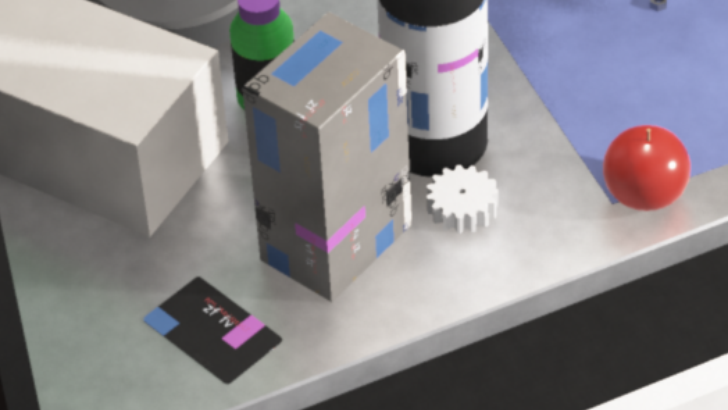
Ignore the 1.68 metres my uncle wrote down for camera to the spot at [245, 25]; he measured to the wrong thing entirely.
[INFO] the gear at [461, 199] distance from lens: 1.85 metres
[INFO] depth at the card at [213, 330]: 1.8 metres
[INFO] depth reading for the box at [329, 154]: 1.71 metres
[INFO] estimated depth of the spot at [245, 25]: 1.88 metres
